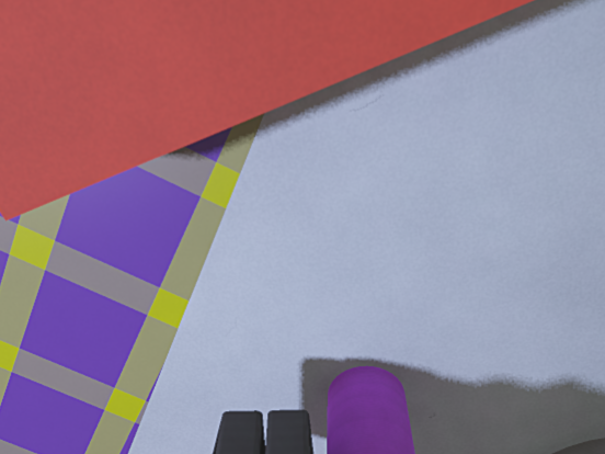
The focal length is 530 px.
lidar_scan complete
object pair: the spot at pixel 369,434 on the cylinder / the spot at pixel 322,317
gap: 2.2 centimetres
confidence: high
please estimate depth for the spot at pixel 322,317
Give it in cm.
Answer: 9.9 centimetres
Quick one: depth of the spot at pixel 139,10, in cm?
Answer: 5.2 centimetres
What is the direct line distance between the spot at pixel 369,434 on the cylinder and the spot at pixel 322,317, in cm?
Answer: 2.2 centimetres
